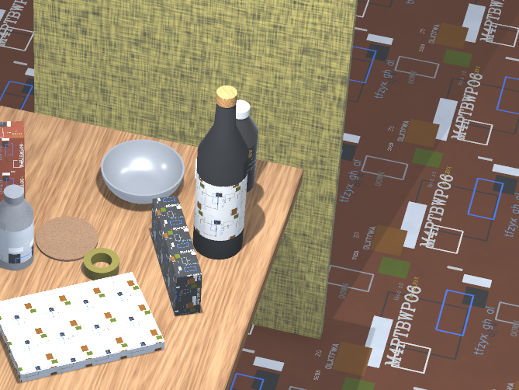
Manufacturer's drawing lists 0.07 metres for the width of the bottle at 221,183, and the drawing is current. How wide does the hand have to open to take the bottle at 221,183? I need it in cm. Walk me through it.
Actual size ~ 7.0 cm (your figure)
So the width is 7.0 cm.
